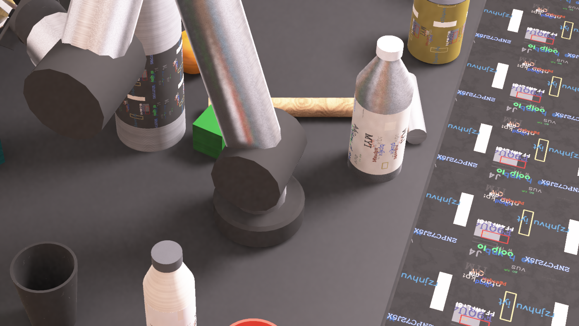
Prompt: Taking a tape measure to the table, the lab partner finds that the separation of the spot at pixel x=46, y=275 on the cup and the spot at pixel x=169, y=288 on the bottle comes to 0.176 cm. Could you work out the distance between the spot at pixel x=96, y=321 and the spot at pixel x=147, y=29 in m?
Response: About 0.329 metres, straight-line.

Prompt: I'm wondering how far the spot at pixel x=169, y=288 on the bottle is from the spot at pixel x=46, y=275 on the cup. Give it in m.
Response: I think there's been a mix-up: it looks like 0.176 metres, not 0.176 cm.

